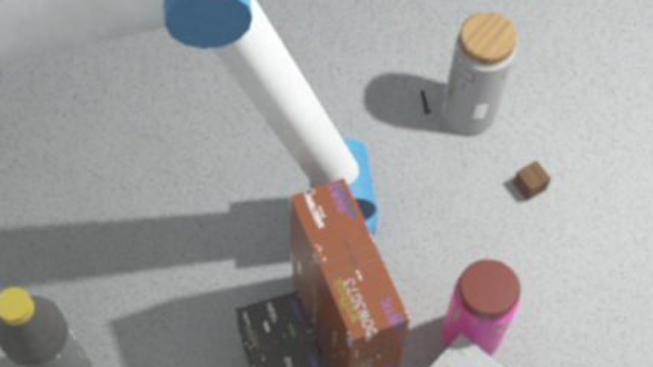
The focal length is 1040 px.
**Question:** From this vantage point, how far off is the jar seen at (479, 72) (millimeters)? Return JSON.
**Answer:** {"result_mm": 1076}

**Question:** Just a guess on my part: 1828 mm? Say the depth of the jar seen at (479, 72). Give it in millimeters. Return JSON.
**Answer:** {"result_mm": 1076}

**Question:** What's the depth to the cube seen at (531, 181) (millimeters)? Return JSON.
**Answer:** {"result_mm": 1137}

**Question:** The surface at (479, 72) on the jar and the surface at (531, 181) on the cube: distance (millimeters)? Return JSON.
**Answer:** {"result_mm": 139}

